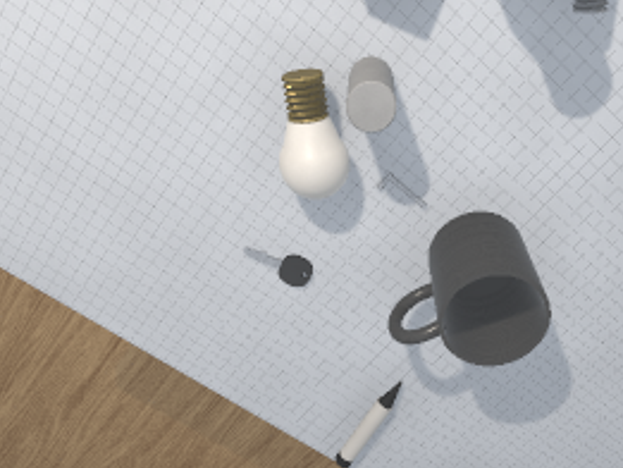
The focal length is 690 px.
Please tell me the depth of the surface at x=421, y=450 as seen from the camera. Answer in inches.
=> roughly 22.9 inches
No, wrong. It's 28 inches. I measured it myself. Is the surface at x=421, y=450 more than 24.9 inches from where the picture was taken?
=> yes
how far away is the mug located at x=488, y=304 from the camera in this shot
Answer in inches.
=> roughly 23.9 inches
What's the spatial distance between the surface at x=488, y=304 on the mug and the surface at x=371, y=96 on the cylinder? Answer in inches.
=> roughly 9 inches
